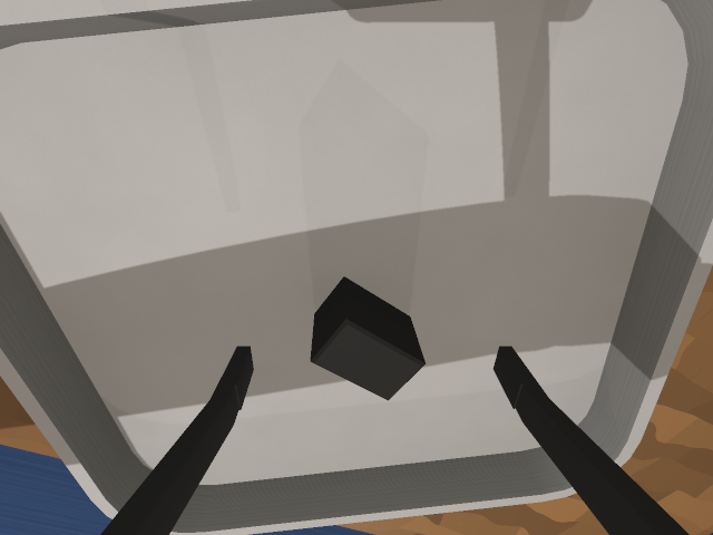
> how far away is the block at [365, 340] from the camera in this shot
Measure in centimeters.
14.1 cm
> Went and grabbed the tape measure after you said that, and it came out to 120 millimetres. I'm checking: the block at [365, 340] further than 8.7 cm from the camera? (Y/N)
Y
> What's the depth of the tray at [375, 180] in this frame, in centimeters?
12.7 cm
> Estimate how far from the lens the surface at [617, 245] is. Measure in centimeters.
14.5 cm
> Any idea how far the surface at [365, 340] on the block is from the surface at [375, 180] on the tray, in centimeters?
5.6 cm
